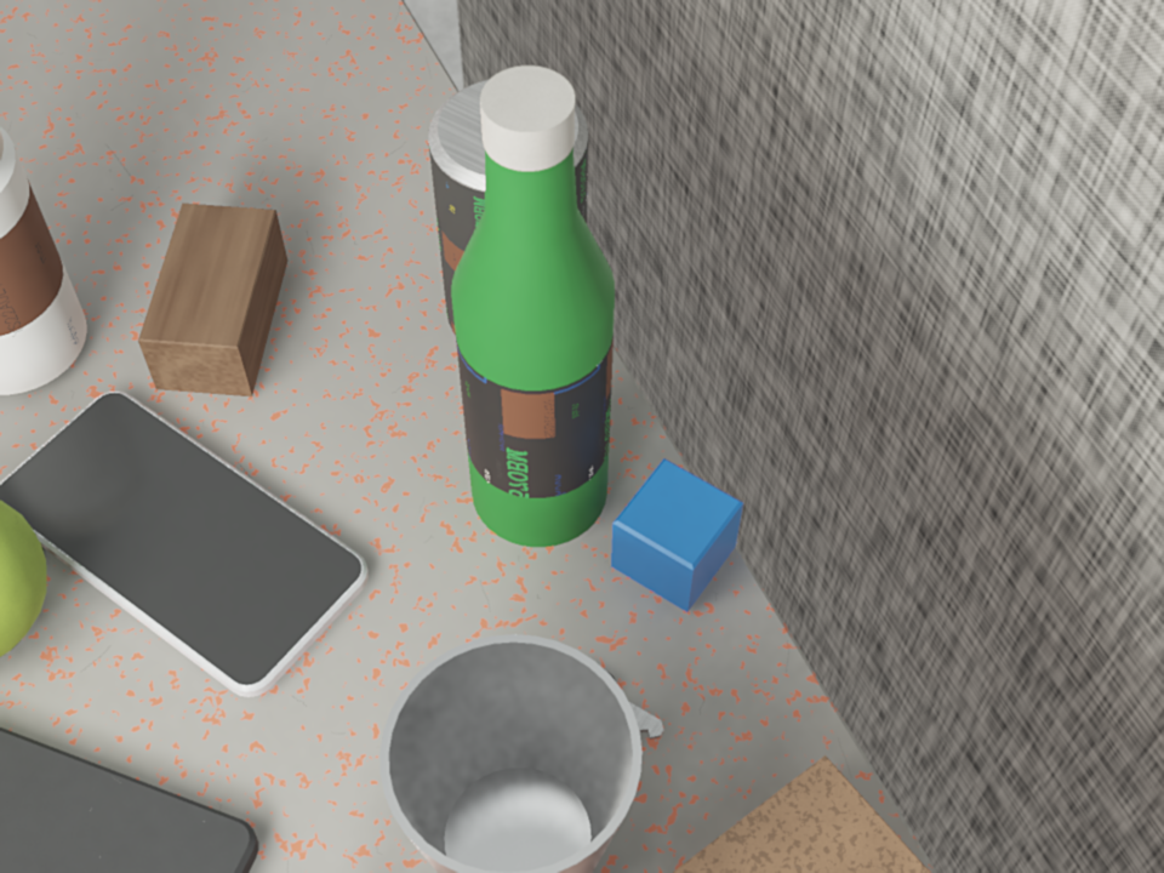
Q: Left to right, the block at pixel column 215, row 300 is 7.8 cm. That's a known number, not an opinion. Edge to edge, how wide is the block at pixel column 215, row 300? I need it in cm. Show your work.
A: Physical size = 7.8 cm (your figure)
So the width is 7.8 cm.
